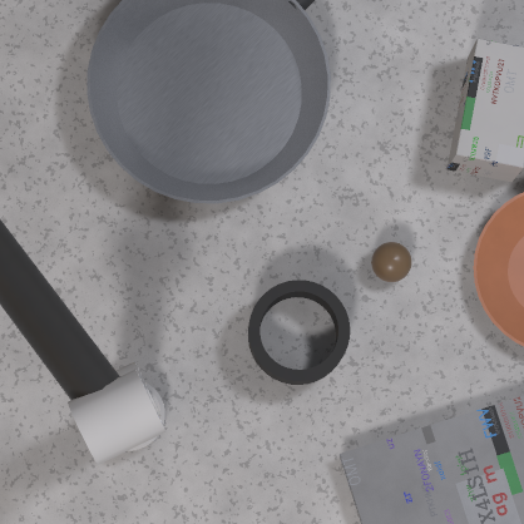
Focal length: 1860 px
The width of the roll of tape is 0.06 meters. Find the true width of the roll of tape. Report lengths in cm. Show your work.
Actual span ≈ 6.0 cm (as stated)
So the width is 6.0 cm.
